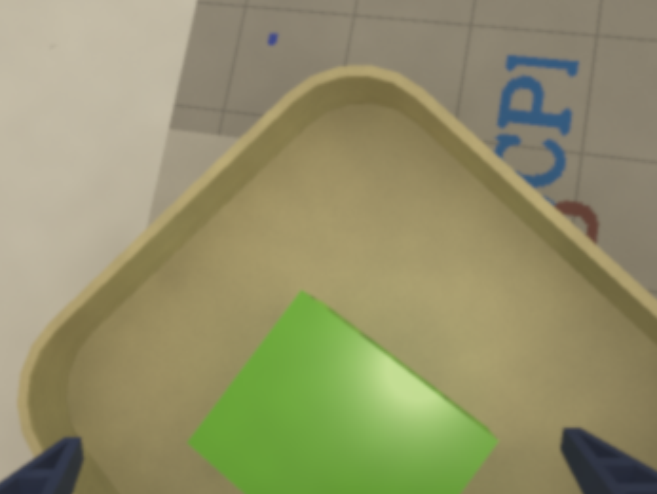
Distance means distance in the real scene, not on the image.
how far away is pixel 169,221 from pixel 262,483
6.9 centimeters
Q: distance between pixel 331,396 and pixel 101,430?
7.7 centimeters
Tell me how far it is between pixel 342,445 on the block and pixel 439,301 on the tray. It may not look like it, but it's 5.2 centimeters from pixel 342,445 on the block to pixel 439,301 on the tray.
5.2 centimeters
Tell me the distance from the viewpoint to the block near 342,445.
15.4 centimeters
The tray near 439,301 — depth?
18.8 centimeters
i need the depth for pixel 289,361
15.8 centimeters
